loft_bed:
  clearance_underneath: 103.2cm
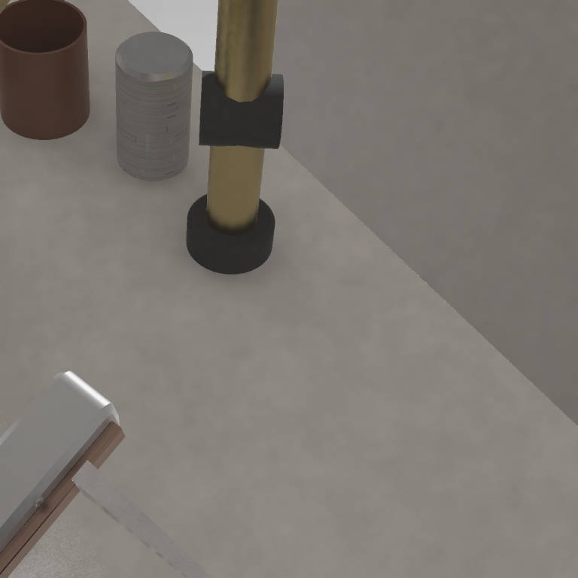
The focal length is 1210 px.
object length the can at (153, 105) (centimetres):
13.3
